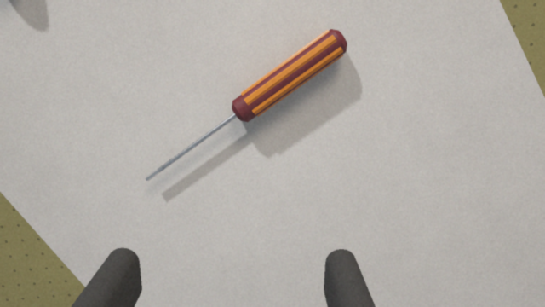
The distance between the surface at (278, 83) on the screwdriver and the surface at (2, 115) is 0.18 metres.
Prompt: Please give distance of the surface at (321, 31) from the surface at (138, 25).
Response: 0.112 metres

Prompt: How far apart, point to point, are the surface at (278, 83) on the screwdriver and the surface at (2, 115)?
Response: 0.18 metres

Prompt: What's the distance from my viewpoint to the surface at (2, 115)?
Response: 0.241 metres

